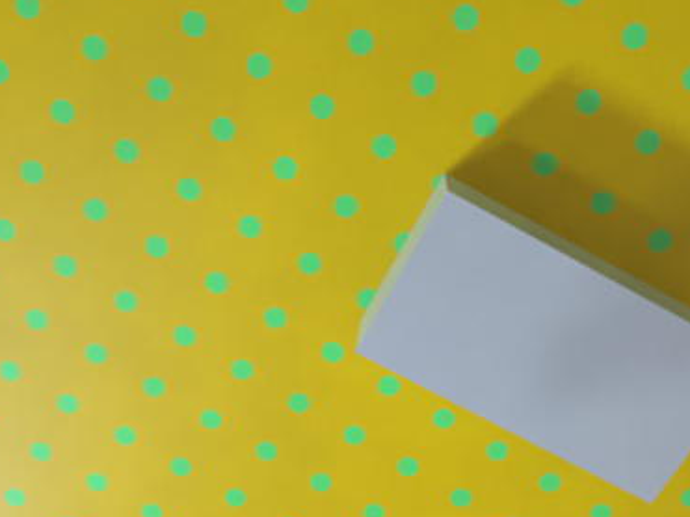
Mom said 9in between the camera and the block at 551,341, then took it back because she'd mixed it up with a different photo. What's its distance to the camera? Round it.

around 8in

